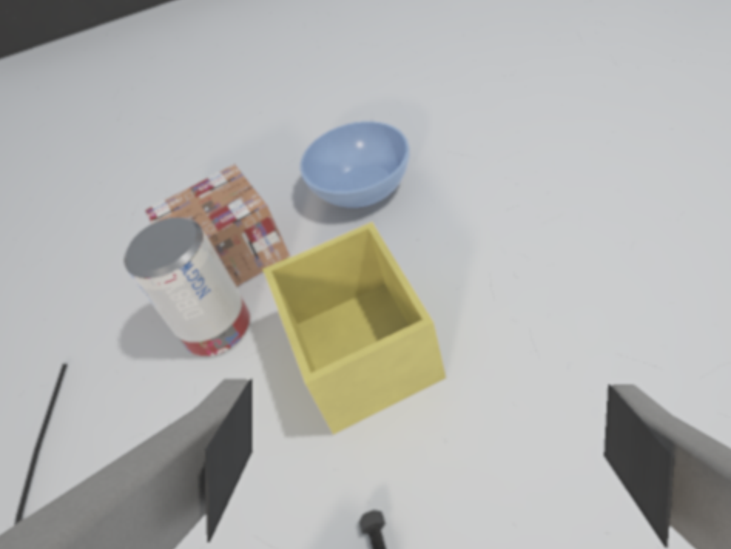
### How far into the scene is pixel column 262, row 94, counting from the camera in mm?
854

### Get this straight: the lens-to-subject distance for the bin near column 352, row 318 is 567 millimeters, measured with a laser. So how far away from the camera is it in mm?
567

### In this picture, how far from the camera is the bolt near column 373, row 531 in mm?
436

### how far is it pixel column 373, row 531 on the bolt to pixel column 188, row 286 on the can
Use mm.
232

